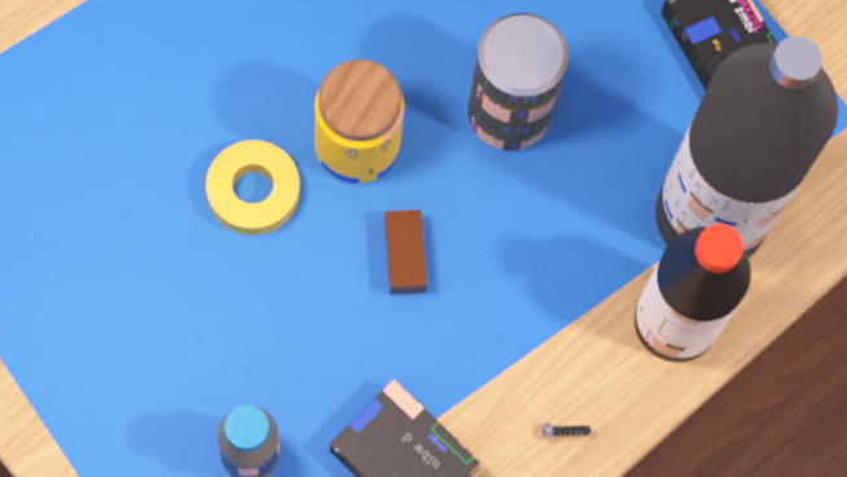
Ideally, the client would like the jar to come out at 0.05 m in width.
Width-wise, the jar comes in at 0.06 m.
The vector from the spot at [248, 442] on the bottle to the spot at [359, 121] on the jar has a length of 0.24 m.
